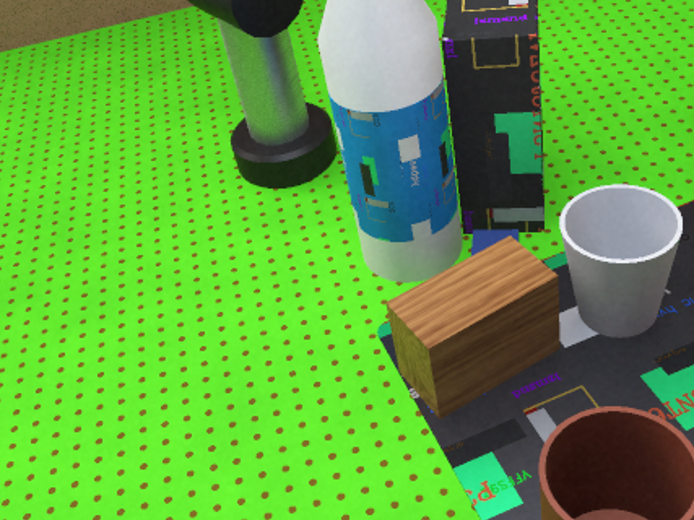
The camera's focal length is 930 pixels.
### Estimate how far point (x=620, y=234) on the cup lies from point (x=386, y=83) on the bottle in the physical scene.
About 18.9 centimetres, straight-line.

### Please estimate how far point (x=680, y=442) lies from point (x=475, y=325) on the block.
Straight line: 14.3 centimetres.

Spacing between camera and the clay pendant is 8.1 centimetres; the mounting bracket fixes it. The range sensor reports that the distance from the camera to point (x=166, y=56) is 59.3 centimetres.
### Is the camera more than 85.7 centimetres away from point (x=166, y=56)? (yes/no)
No.

